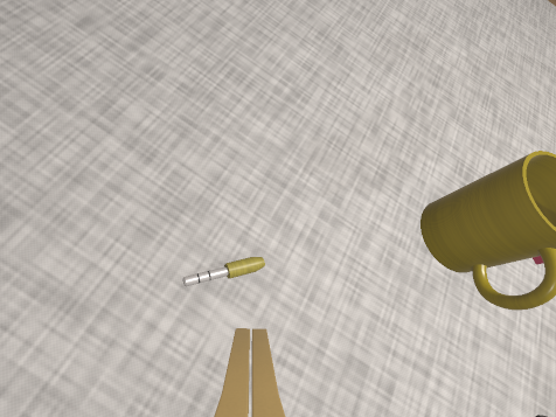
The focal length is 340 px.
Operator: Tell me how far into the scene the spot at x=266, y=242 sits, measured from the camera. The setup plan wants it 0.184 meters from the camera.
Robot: 0.255 meters
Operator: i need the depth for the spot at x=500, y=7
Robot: 0.533 meters
